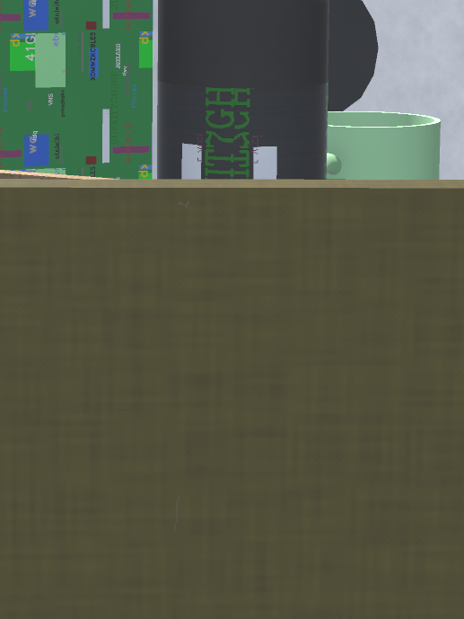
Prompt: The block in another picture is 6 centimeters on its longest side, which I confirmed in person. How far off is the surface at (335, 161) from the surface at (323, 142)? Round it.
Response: 22 centimeters

